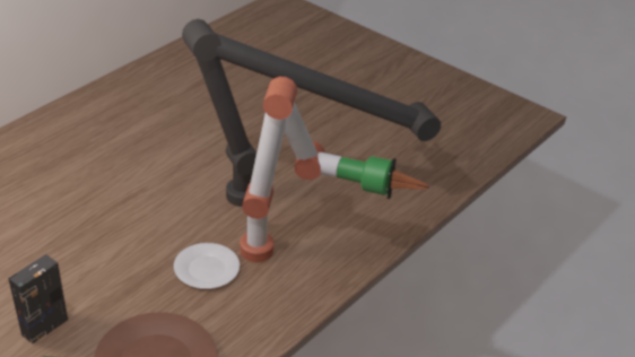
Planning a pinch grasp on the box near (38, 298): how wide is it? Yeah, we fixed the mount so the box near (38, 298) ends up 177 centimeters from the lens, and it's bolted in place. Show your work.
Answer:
Depth ~ 177.0 cm (given)
Opposite edges: (15, 305), (62, 293)
Apparent span = sqrt((62 - 15)**2 + (305 - 293)**2) = 49 px
Focal length ~ 920 px
True span = depth * apparent span / focal length = 177.0 * 49 / 920 = 9.4 cm
